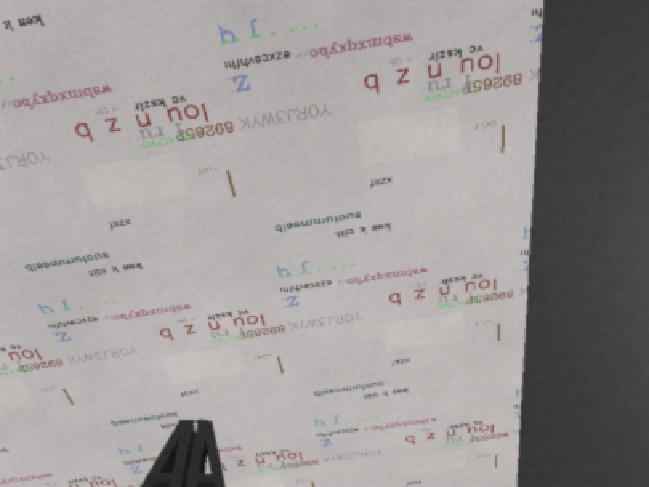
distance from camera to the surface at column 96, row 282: 21.2 cm.
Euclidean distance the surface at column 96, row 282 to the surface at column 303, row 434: 9.9 cm.
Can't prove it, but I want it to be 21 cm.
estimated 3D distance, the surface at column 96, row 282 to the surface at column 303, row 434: 9.9 cm.
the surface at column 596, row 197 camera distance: 20.6 cm.
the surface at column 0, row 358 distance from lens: 22.8 cm.
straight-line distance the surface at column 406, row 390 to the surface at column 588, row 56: 12.7 cm.
